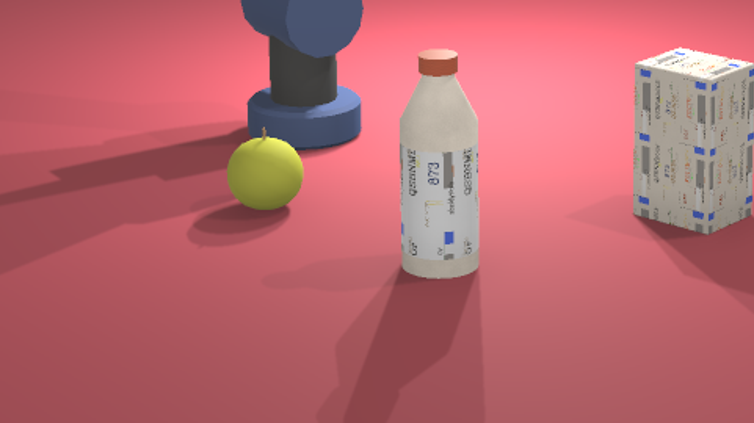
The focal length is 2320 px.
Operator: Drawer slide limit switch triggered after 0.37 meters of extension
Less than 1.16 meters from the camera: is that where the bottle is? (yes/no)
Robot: No
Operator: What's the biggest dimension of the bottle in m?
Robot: 0.18 meters
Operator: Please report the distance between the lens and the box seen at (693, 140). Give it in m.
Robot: 1.84 meters
